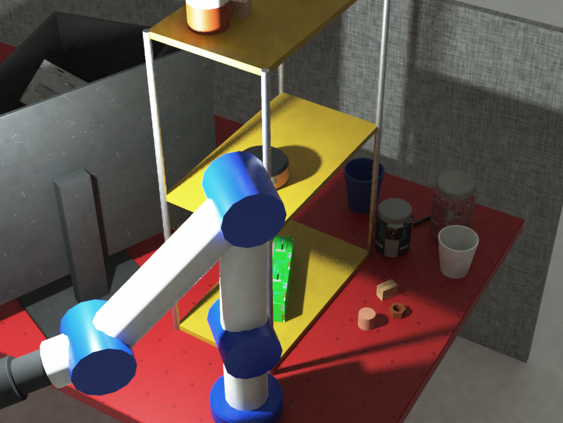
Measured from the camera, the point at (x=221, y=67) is 2.57 m away.
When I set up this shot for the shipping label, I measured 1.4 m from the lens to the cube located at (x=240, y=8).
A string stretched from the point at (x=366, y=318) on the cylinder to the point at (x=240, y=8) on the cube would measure 0.61 m.
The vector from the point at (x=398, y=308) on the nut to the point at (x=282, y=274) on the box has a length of 0.21 m.
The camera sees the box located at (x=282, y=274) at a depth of 1.78 m.
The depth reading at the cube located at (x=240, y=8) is 1.4 m.
